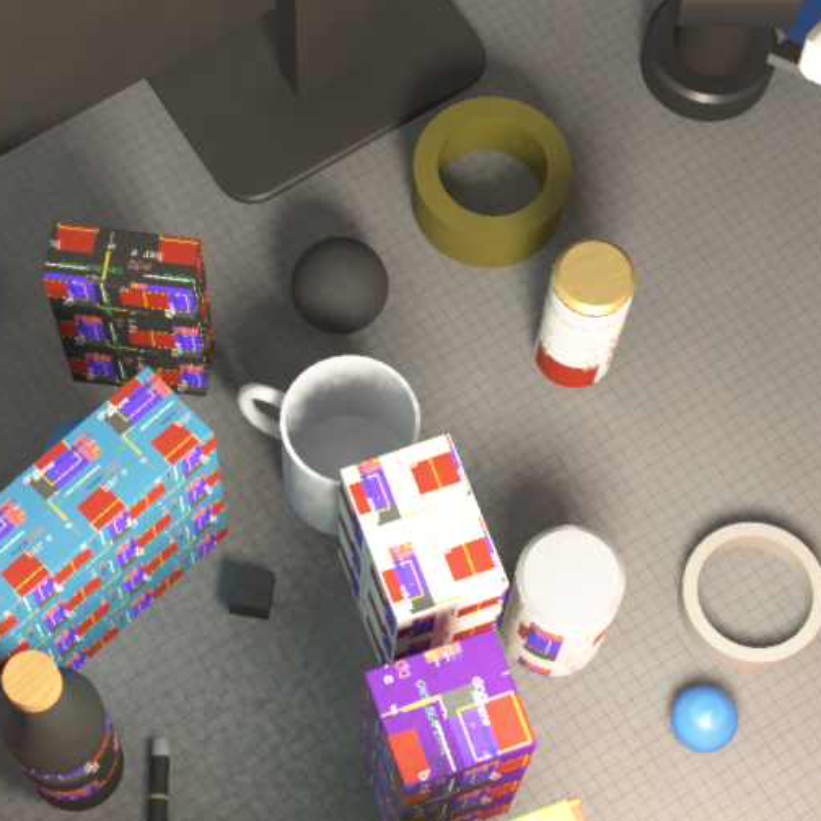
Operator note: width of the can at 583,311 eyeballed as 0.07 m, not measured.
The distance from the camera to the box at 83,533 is 1.21 m.
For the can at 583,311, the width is 0.05 m.
